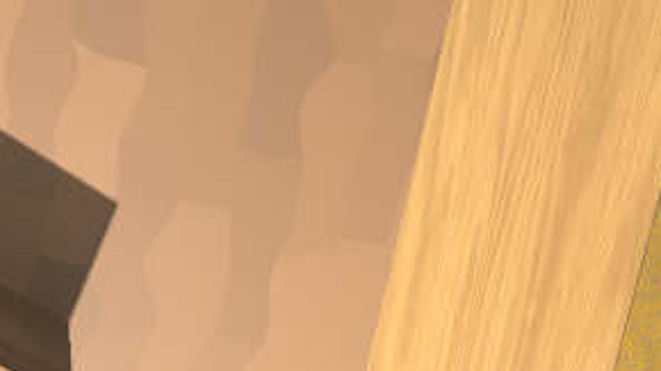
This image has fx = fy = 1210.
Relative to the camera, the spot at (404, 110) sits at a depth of 40.3 centimeters.
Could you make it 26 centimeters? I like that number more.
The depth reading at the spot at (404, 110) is 40.3 centimeters.
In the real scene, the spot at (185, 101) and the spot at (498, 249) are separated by 12.4 centimeters, point to point.
